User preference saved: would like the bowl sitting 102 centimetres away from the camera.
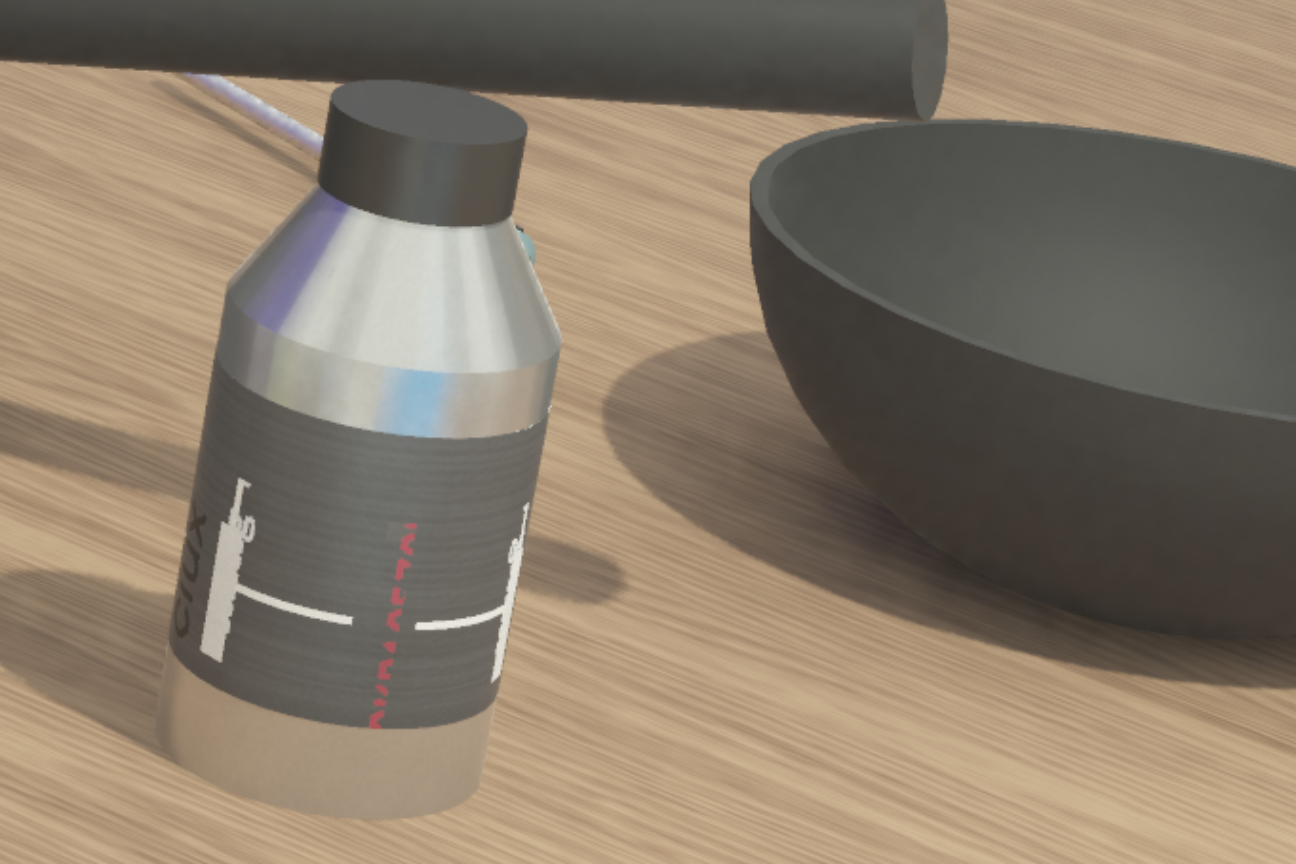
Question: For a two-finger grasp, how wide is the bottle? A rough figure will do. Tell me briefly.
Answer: Maybe 5 centimetres.

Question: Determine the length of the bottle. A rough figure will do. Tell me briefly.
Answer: 11 centimetres.

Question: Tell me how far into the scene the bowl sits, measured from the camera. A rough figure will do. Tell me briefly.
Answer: I'd say 116 centimetres.

